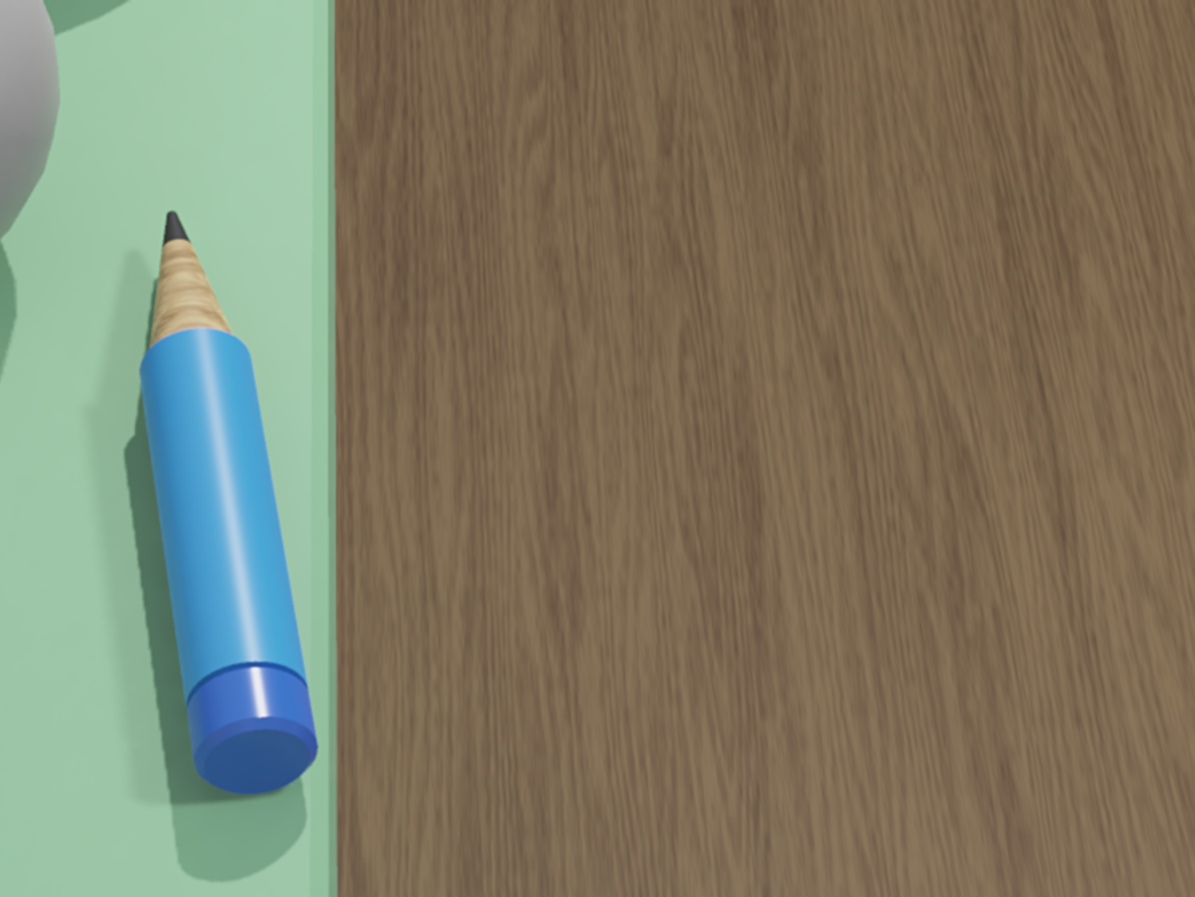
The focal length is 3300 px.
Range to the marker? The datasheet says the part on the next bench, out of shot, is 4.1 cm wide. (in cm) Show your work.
Actual span ≈ 1.3 cm
Edge pixels: (160, 511), (274, 492)
Span in the image = √((274 − 160)² + (511 − 492)²) = 116 px
Depth = focal length × actual span / span in the image = 3300 × 1.3 / 116 = 37.0 cm
